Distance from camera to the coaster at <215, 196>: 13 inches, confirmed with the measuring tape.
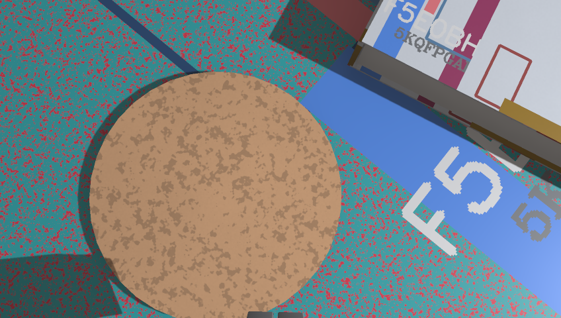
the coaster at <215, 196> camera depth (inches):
13
